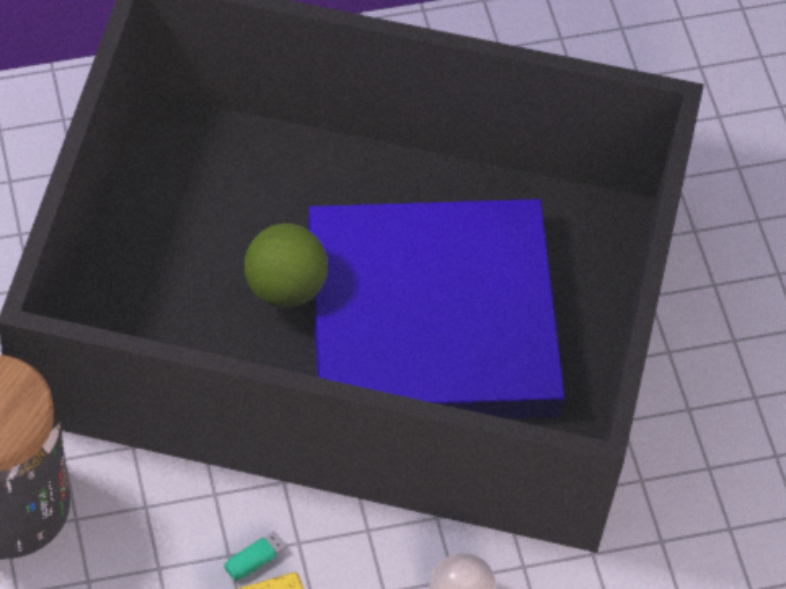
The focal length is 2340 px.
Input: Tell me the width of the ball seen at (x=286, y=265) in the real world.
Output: around 0.05 m
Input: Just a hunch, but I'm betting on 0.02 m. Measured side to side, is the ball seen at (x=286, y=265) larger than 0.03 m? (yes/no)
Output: yes
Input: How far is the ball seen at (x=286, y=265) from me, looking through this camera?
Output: around 1.55 m
